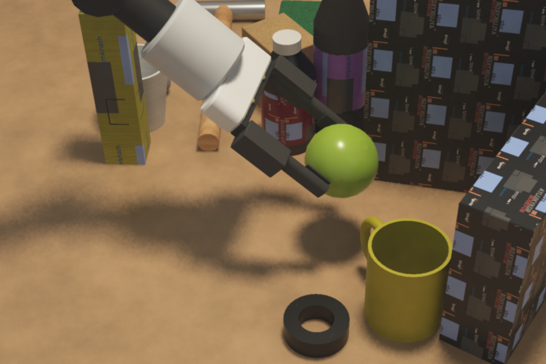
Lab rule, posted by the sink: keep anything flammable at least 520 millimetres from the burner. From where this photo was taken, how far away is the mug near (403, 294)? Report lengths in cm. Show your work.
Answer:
Real size ≈ 11.0 cm
Endpoints: (400, 342), (407, 219)
Size in the image = √((407 − 400)² + (342 − 219)²) = 123 px
Focal length ≈ 930 px
Distance = focal length × real size ÷ size in the image = 930 × 11.0 ÷ 123 = 83.2 cm
